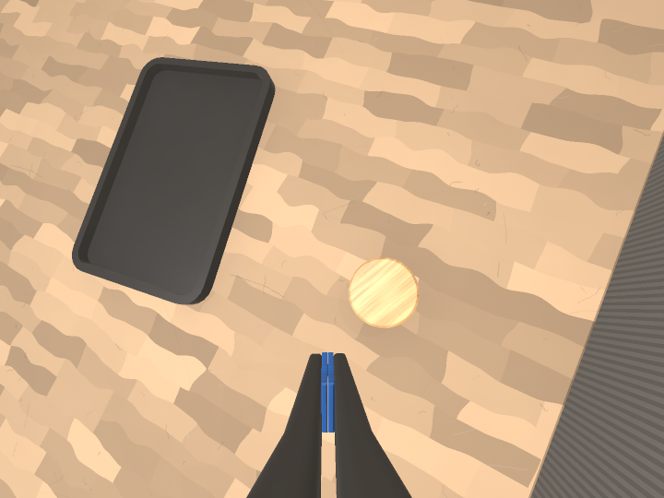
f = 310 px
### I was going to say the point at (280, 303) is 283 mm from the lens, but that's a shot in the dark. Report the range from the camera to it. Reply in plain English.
245 mm or so.

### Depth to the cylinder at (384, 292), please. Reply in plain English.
That's 183 mm.

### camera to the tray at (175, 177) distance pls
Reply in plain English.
The tray at (175, 177) sits about 287 mm away.

